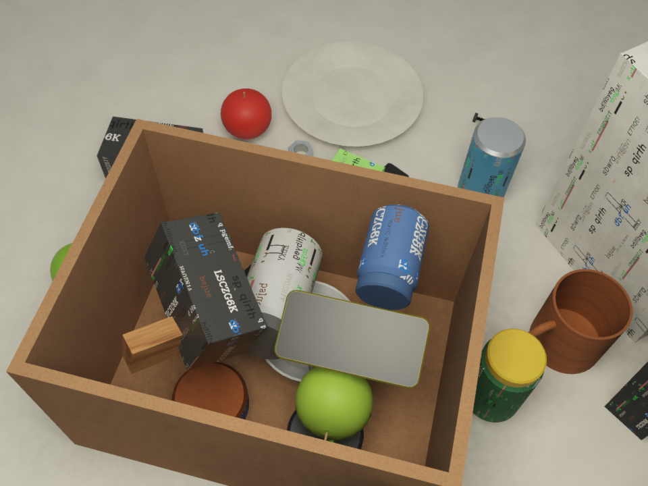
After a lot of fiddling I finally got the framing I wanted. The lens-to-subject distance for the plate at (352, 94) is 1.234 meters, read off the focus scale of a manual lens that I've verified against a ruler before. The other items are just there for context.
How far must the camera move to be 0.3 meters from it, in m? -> 0.934
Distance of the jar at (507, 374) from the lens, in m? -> 0.827
